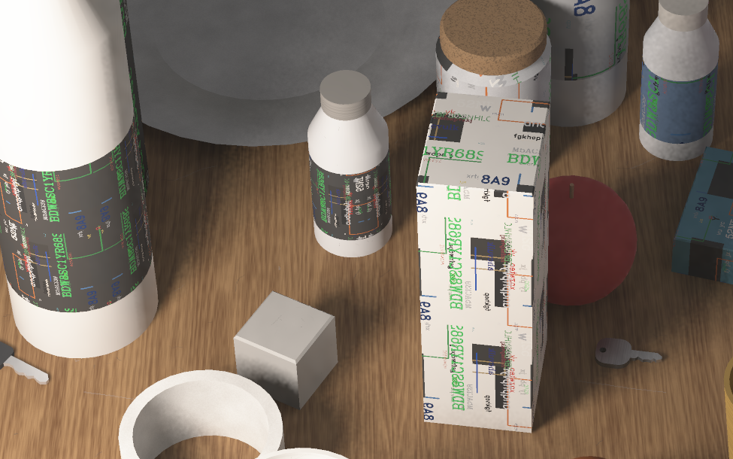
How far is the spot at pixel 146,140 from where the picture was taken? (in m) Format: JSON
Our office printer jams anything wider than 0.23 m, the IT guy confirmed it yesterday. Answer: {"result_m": 1.78}
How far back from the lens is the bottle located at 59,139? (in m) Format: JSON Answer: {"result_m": 1.53}
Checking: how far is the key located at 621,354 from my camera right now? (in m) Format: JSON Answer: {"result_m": 1.63}
